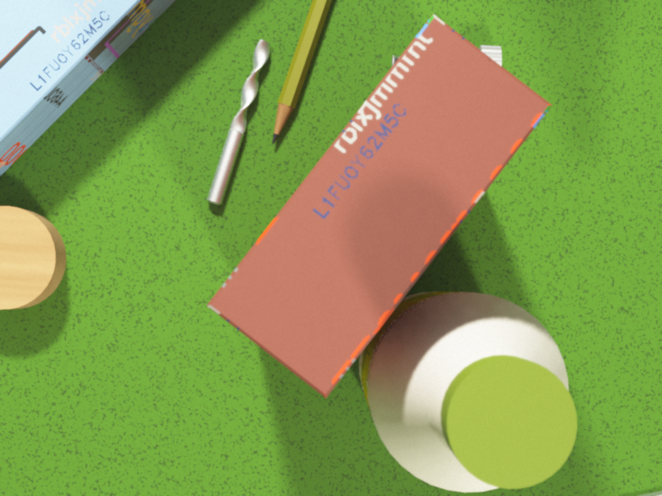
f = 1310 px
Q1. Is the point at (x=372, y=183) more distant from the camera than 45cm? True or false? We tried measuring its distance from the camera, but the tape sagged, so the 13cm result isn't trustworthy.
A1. false

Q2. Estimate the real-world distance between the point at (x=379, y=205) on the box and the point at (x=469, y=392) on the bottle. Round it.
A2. 7cm

